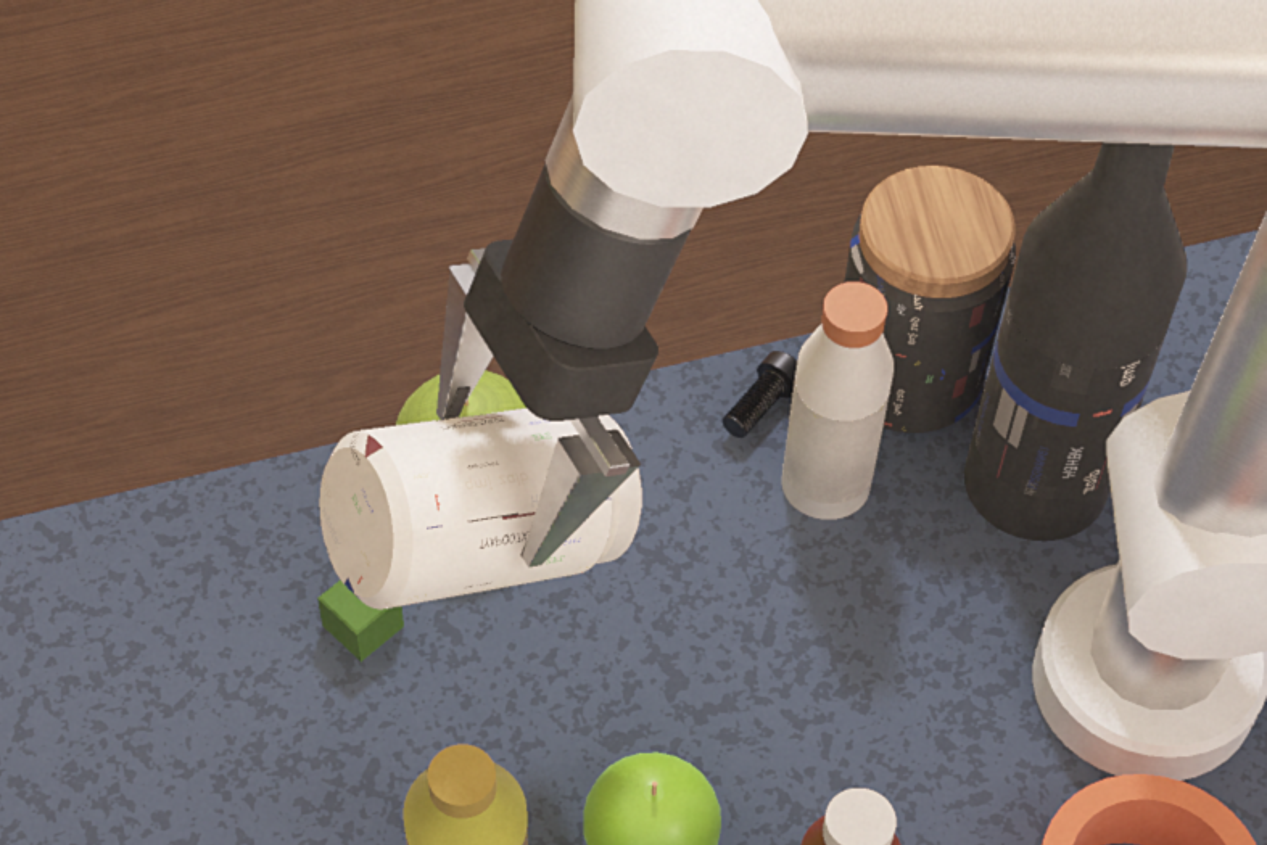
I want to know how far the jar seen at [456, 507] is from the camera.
996 mm
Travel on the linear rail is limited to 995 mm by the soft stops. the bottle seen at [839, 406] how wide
45 mm
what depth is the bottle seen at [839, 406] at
1149 mm
